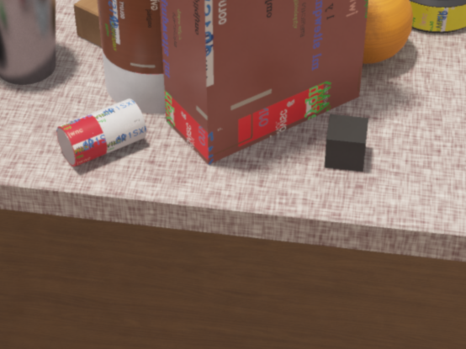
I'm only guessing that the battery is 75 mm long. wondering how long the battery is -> About 67 mm.
